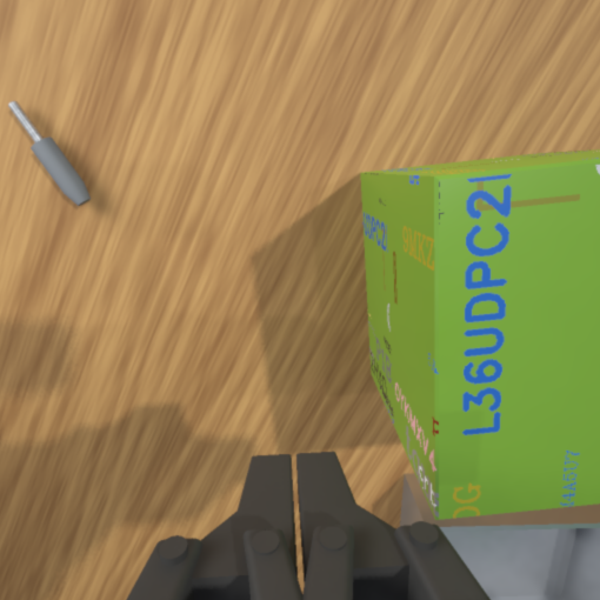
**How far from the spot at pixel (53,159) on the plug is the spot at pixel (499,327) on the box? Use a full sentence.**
The straight-line distance between the spot at pixel (499,327) on the box and the spot at pixel (53,159) on the plug is 17.8 centimeters.

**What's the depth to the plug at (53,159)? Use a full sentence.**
Along the camera's viewing axis, the plug at (53,159) is 17.8 centimeters out.

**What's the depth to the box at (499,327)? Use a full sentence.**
Seen from the camera, the box at (499,327) lies at a depth of 11.1 centimeters.

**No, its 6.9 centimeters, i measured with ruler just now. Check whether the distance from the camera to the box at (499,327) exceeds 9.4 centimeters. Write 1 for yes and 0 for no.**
0

